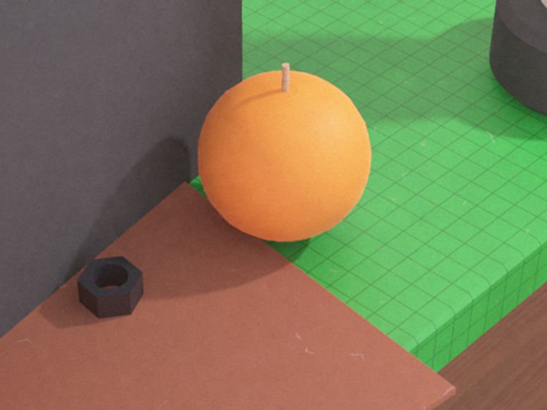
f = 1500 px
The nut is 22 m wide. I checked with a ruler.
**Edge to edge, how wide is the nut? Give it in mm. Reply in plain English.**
That 22 m doesn't fit this picture. I'd estimate 22 millimeters.

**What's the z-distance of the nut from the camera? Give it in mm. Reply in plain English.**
I'd say 515 millimeters.

